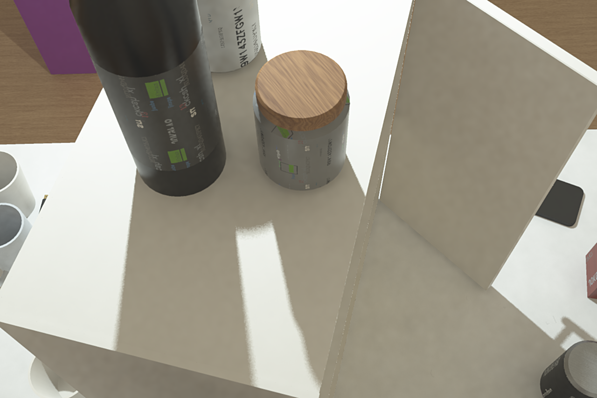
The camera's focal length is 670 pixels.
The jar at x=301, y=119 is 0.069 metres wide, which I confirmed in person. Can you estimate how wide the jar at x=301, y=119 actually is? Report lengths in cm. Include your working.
True span = 6.9 cm (given)
No estimate is needed, so the answer is 6.9 cm.
